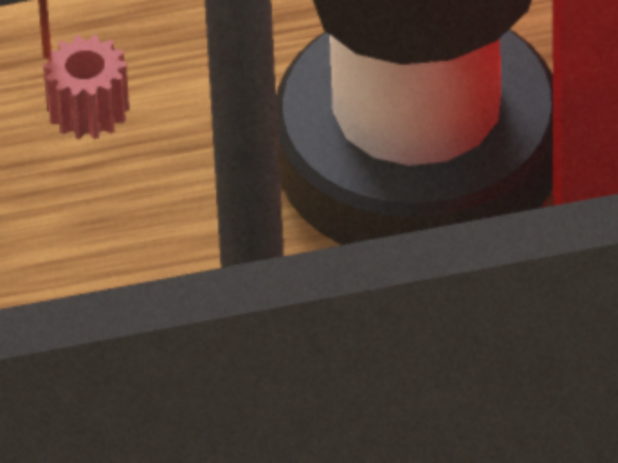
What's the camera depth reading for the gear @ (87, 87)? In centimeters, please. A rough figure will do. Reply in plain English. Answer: Estimated at 238 cm.
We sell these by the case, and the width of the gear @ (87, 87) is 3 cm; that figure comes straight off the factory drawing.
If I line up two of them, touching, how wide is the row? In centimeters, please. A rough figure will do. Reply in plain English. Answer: It works out to 6 cm.
